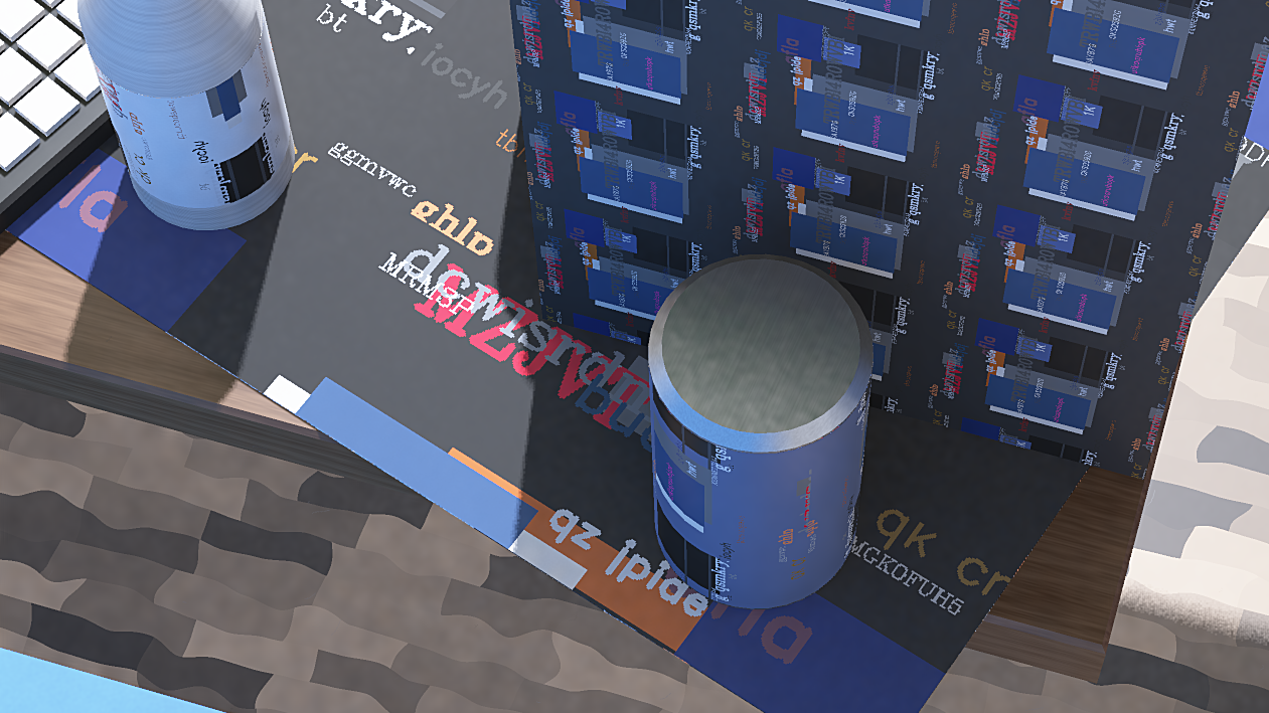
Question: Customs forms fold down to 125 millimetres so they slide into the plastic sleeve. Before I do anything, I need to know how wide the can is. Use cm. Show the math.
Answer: Depth: about 88.7 cm
Endpoints: (651, 431), (865, 431)
Size in the image = 865 - 651 = 214 px
Focal length: about 2990 px
True size = depth * size in the image / focal length = 88.7 * 214 / 2990 = 6.3 cm
